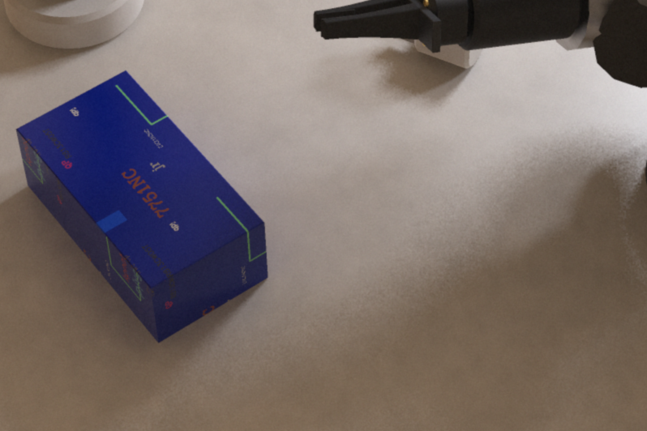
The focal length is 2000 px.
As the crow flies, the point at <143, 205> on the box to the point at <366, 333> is 0.18 metres.
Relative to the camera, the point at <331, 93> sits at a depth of 1.51 metres.
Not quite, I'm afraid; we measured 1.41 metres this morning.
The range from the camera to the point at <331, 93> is 1.41 metres.
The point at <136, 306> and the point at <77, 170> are 0.1 metres apart.
